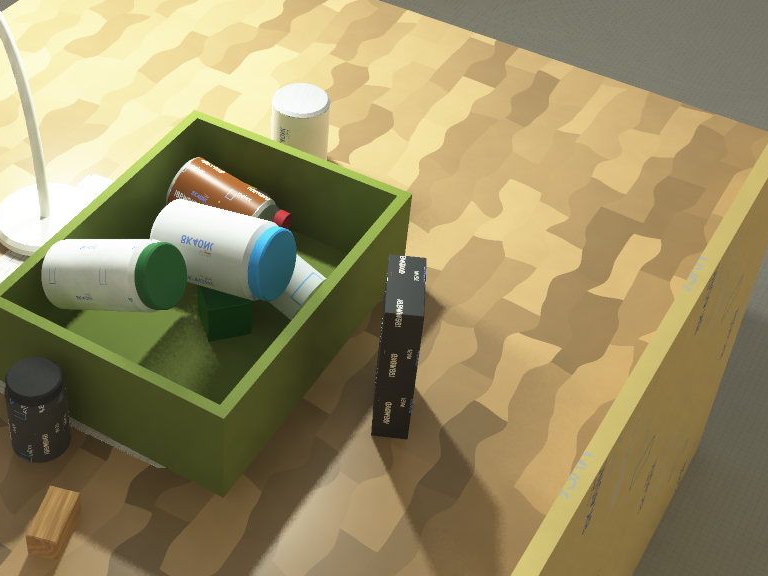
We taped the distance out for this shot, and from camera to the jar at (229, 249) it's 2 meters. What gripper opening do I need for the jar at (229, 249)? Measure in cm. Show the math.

Depth ≈ 200.0 cm (from the question)
Edge pixels: (213, 288), (232, 212)
Span in the image = √((232 − 213)² + (288 − 212)²) = 78 px
Focal length ≈ 1350 px
Physical span = depth × span in the image / focal length = 200.0 × 78 / 1350 = 11.6 cm
